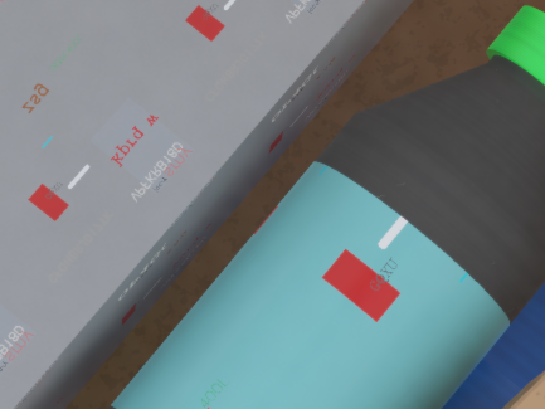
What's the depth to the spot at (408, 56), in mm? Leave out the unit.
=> 894
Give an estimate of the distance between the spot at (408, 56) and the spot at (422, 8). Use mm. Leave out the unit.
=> 13
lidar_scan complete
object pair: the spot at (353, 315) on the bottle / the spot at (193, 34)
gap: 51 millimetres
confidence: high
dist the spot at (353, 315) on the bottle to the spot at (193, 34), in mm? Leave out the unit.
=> 51
